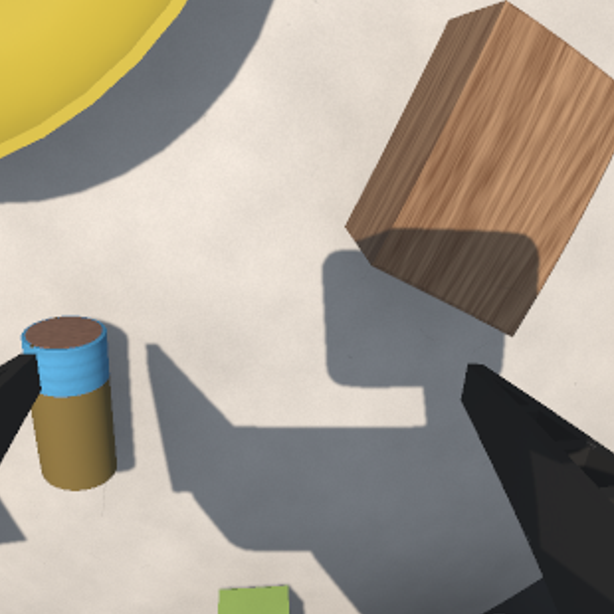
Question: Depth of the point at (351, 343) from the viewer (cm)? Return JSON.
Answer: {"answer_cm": 17.9}

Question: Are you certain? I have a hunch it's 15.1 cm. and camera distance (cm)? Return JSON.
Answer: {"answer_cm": 17.9}

